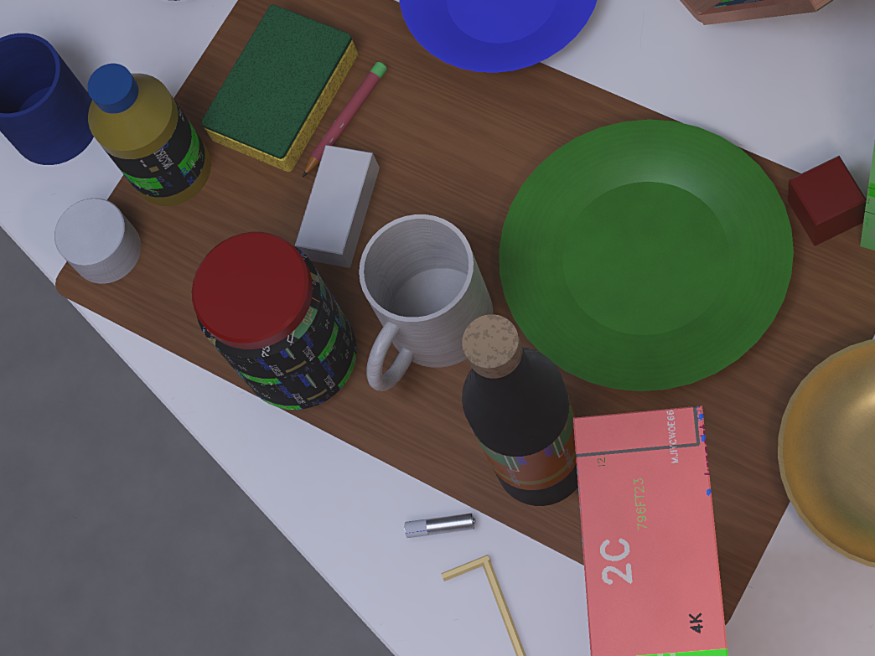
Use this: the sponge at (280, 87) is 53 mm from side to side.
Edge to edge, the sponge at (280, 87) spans 53 mm.
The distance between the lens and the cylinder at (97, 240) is 870 mm.
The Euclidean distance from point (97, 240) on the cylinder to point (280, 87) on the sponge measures 121 mm.
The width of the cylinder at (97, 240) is 44 mm.
